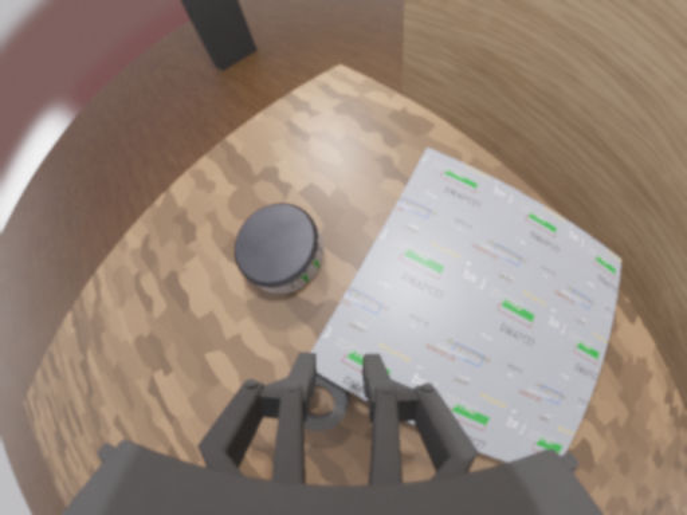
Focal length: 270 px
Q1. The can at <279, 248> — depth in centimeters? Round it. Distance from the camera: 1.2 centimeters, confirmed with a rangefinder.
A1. That 1.2 centimeters doesn't fit this picture. I'd estimate 24 centimeters.

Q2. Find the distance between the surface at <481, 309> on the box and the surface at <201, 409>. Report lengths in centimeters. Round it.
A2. Approximately 29 centimeters

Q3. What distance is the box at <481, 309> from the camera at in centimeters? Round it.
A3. Approximately 20 centimeters

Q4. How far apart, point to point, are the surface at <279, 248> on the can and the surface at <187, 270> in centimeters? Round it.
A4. Approximately 14 centimeters

